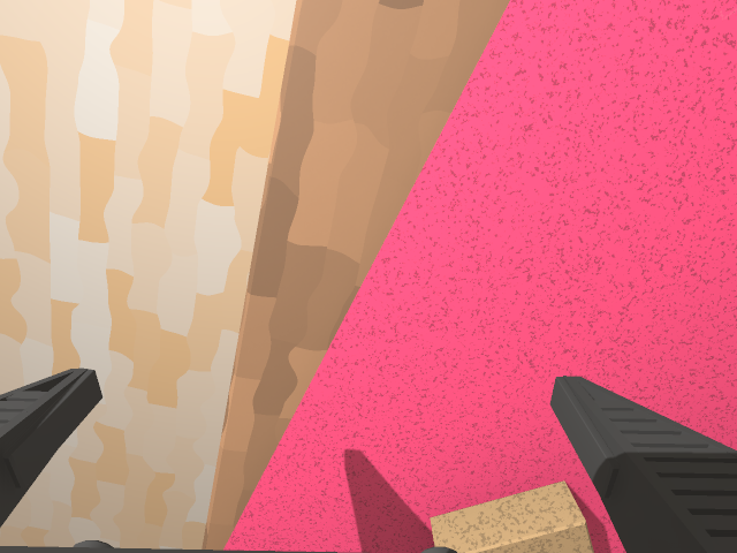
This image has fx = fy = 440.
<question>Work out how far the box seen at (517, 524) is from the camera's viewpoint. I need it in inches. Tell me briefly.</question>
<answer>7.2 inches or so.</answer>
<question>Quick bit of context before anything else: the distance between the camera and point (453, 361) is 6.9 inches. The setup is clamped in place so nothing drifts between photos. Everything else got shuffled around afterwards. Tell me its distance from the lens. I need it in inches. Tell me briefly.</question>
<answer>Based on your figure, 6.9 inches.</answer>
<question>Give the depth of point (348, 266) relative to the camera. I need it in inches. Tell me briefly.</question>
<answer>It's 6.4 inches away.</answer>
